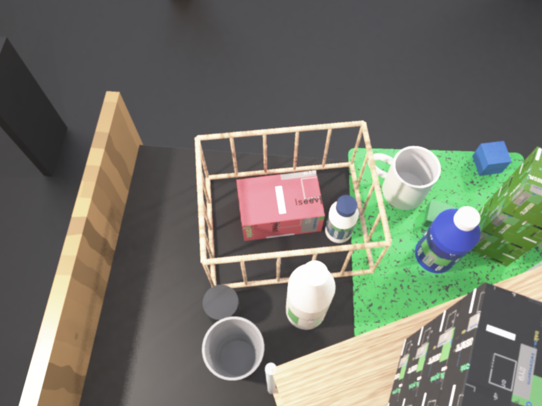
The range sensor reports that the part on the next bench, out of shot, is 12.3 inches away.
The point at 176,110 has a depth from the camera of 80.1 inches.
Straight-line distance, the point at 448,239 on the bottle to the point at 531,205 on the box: 4.4 inches.
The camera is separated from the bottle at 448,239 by 26.9 inches.
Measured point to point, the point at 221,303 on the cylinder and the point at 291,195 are 7.6 inches apart.
